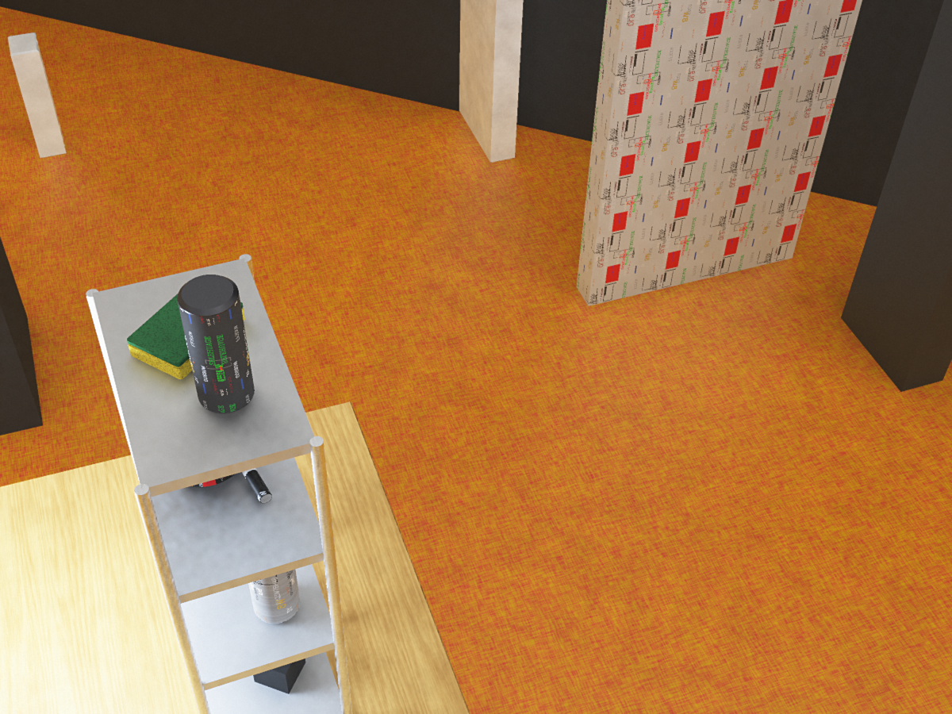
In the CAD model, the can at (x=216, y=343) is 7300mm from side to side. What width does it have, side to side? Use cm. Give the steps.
7300mm can't be right, so I'll go by the picture.
Depth ≈ 108.4 cm
Endpoints: (188, 349), (245, 338)
Apparent size = √((245 - 188)² + (349 - 338)²) = 58 px
Focal length ≈ 1220 px
Actual size = depth × apparent size / focal length = 108.4 × 58 / 1220 = 5.2 cm
